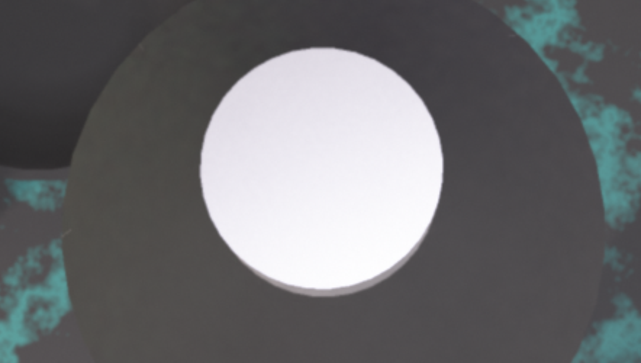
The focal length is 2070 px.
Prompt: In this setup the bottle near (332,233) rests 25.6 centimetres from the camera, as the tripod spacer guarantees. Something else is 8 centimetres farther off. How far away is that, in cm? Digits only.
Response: 33.6

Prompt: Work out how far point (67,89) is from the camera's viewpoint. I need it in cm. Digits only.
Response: 57

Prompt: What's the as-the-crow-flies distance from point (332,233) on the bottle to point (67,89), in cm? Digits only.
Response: 32.4

